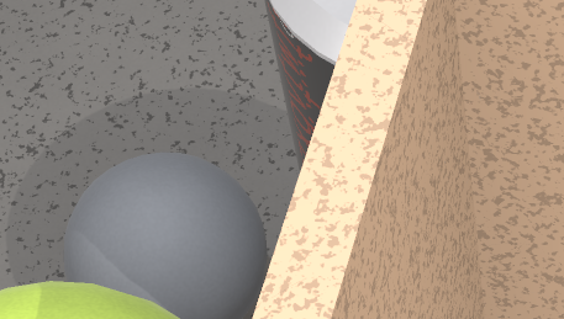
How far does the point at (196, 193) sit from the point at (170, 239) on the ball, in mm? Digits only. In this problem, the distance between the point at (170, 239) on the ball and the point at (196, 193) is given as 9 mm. 9
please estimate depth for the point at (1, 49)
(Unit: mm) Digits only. 388
